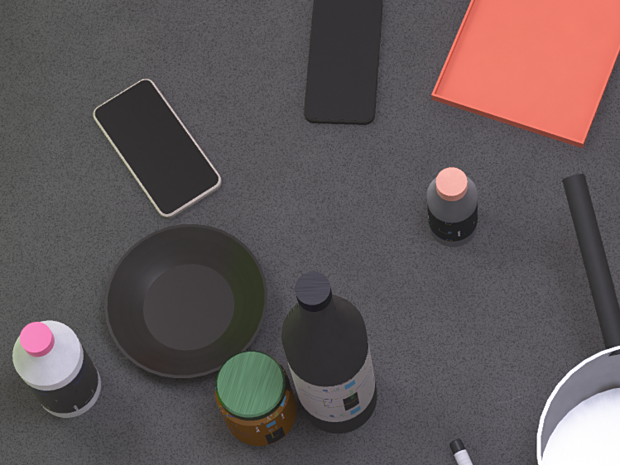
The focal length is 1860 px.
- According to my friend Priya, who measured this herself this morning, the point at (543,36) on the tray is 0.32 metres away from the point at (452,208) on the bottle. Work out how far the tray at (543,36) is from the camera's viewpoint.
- 2.39 metres.
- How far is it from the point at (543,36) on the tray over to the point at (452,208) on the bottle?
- 0.32 metres.
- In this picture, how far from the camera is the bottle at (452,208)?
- 2.2 metres.
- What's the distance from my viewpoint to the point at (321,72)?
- 2.39 metres.
